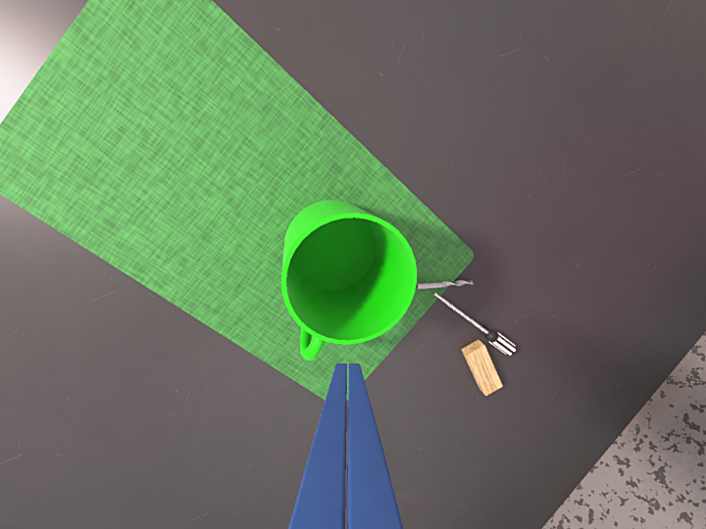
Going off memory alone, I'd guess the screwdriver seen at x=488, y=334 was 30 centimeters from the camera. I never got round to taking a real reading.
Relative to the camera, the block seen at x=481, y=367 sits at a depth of 38 centimeters.
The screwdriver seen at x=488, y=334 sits 37 centimeters from the camera.
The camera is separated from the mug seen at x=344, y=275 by 33 centimeters.
